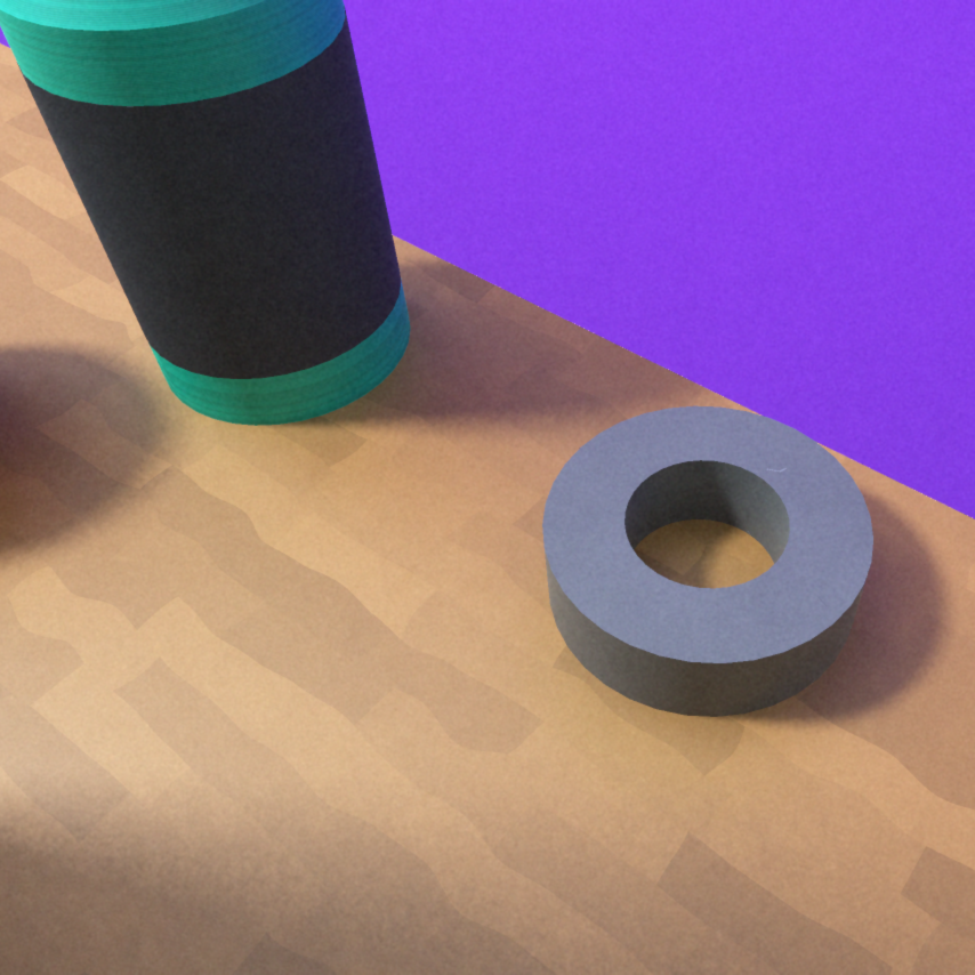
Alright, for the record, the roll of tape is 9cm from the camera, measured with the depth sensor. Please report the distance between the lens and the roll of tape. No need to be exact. 9cm
